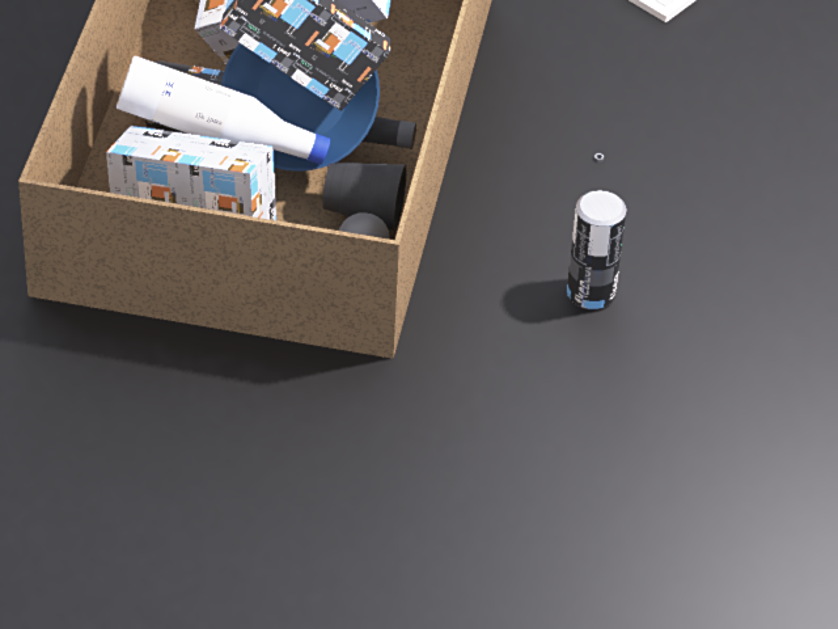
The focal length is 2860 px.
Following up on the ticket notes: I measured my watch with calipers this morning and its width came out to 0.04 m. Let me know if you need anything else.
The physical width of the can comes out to 0.05 m.
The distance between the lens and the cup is 3.12 m.
